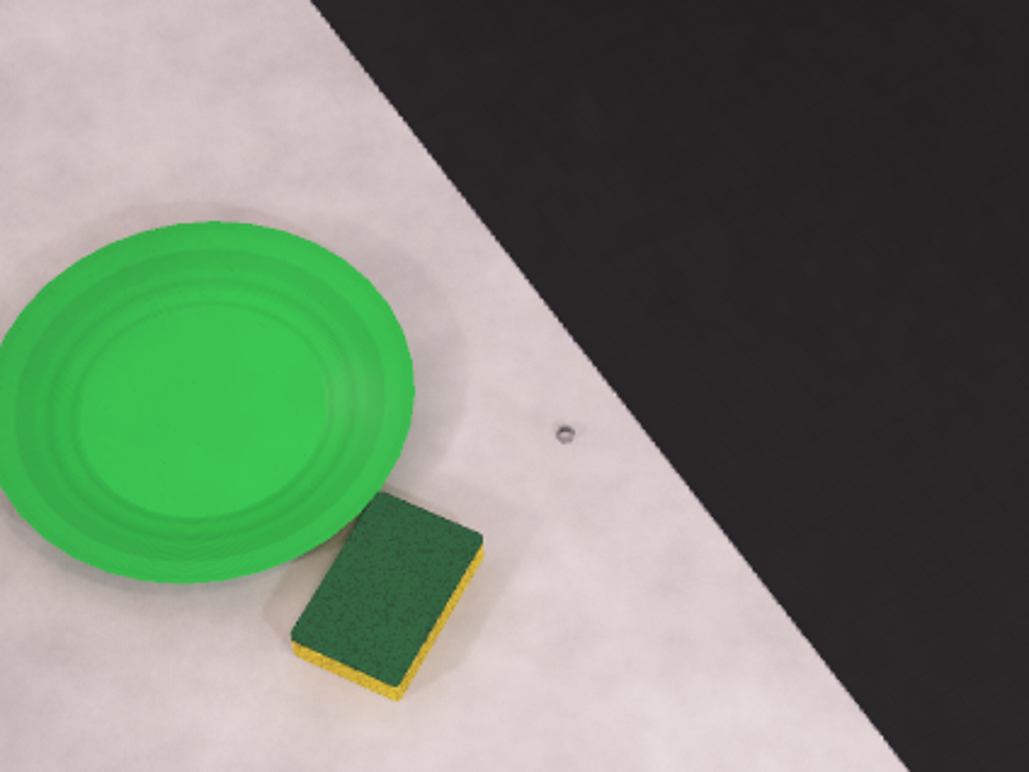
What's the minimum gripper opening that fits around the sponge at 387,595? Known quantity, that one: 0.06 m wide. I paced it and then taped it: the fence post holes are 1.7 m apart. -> 0.06 m.
